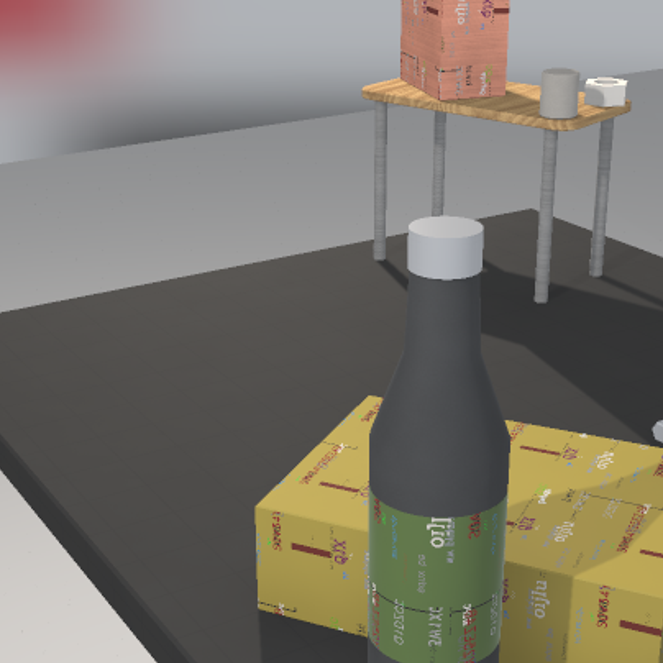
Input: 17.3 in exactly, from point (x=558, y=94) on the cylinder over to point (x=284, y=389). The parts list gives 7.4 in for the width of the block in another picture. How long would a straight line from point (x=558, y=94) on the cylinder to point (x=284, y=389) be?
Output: 17.3 in
